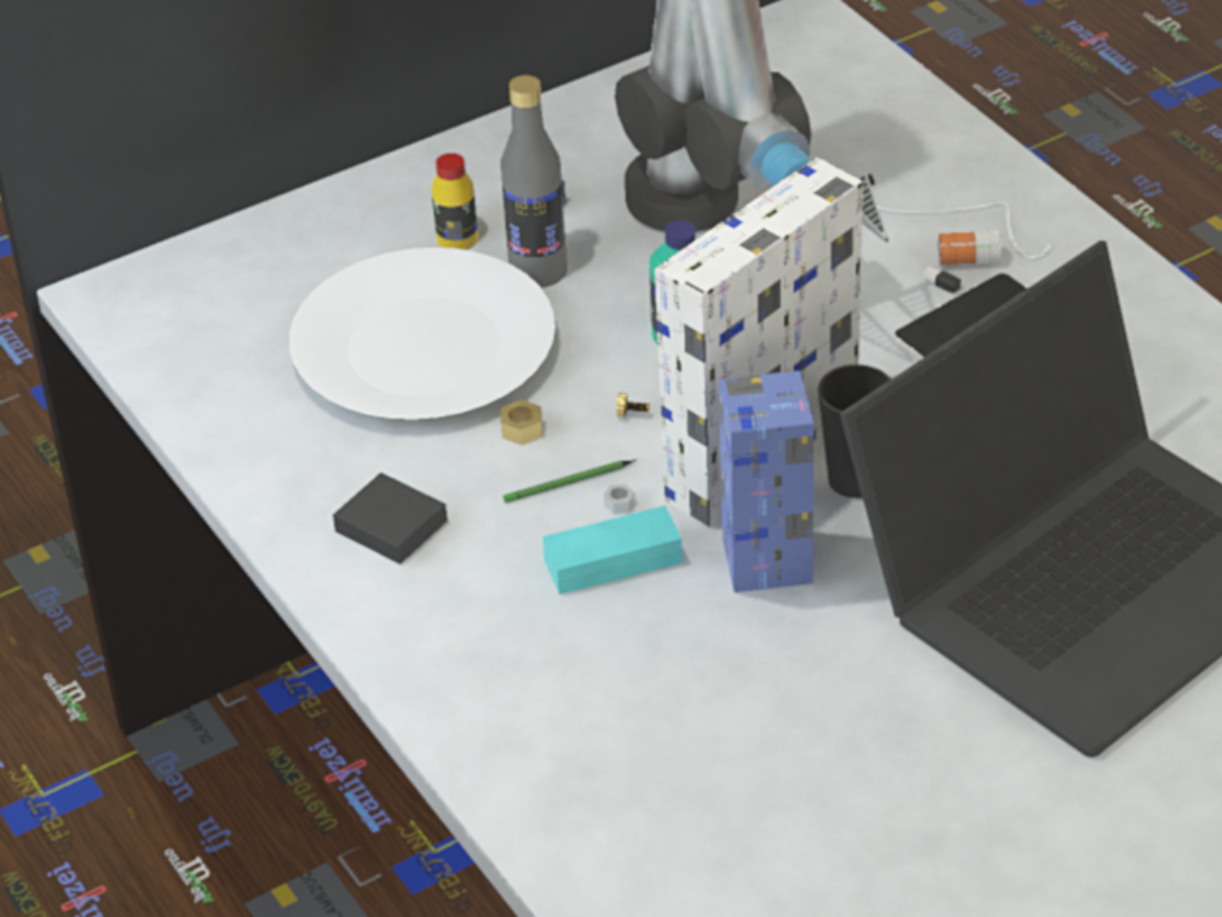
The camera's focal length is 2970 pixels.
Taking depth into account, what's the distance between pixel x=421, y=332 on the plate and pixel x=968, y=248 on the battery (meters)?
0.56
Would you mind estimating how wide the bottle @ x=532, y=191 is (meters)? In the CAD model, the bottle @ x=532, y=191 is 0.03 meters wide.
0.03
